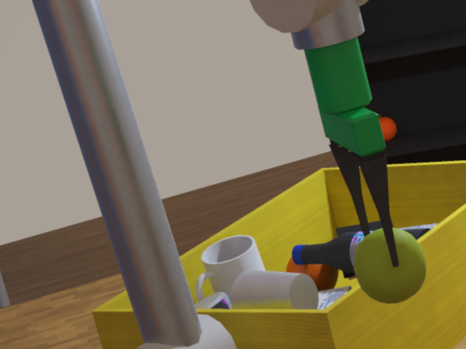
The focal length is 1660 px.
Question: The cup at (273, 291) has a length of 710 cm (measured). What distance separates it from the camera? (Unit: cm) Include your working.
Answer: 710 cm can't be right, so I'll go by the picture.
Real size ≈ 11.5 cm
Endpoints: (232, 289), (317, 289)
Size in pixels = 317 - 232 = 85 px
Distance = focal length · real size / size in pixels = 1660 · 11.5 / 85 = 224.6 cm
